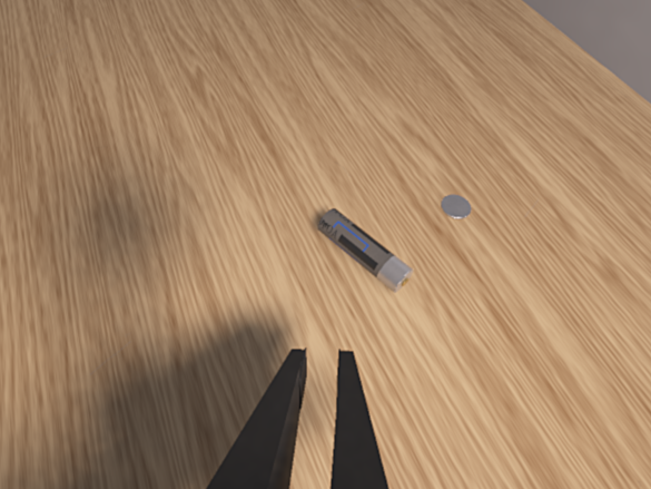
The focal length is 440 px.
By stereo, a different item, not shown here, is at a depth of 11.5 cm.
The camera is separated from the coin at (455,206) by 31 cm.
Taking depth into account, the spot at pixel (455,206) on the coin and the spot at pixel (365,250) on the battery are 8.7 cm apart.
